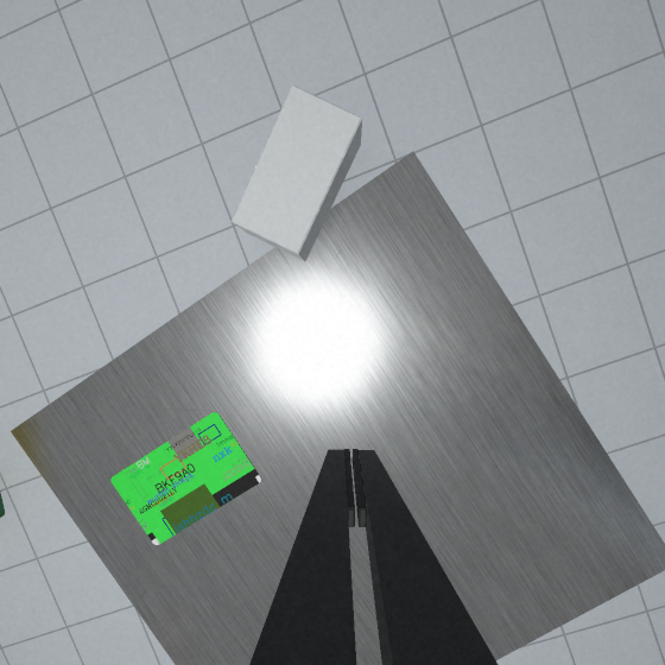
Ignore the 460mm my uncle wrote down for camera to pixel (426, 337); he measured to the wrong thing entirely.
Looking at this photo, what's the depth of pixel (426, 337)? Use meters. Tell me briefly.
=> Measured from the camera, pixel (426, 337) is 0.203 m away.
